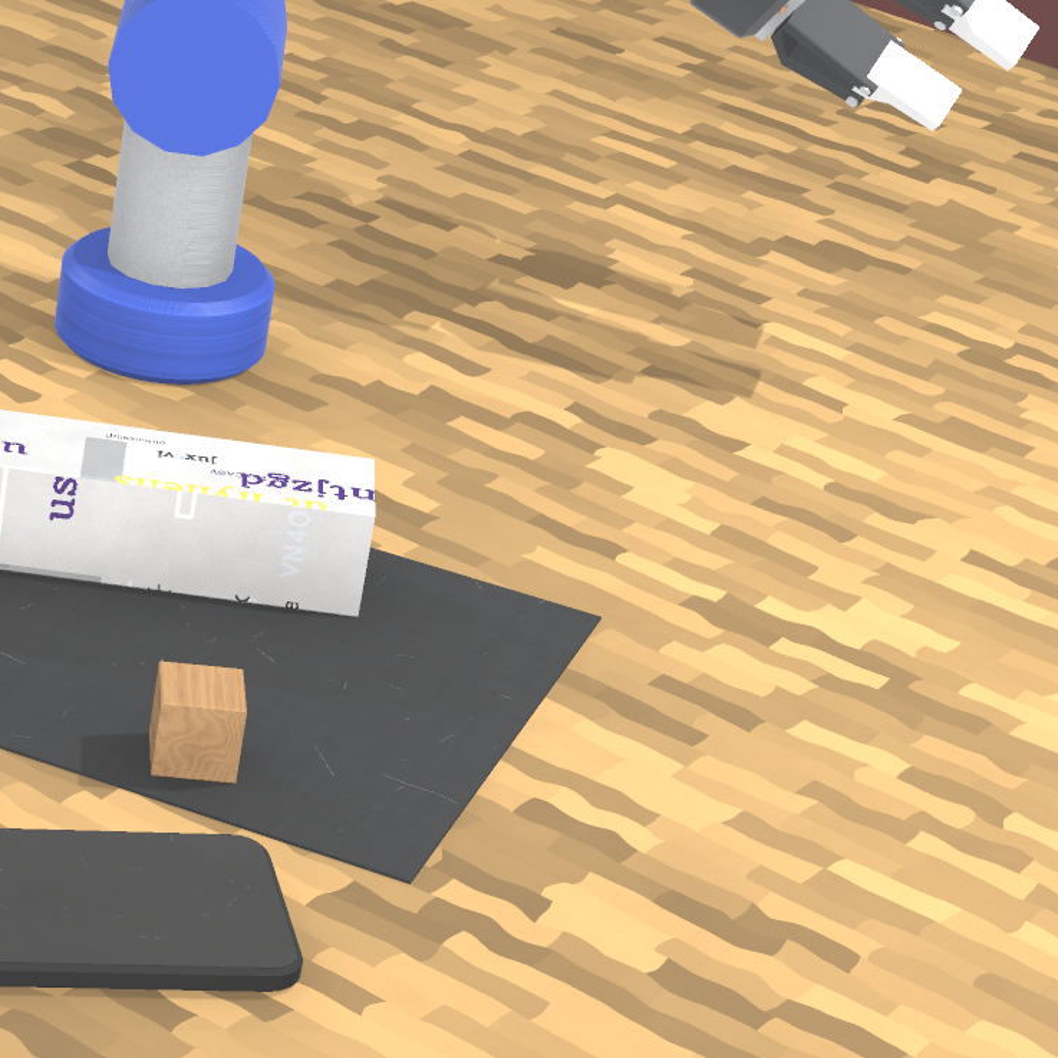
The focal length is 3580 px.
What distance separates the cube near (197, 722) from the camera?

112.2 cm

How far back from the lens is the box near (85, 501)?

122.7 cm

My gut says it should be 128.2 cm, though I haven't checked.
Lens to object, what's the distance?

122.7 cm

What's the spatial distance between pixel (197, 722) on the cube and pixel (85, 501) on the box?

13.2 cm

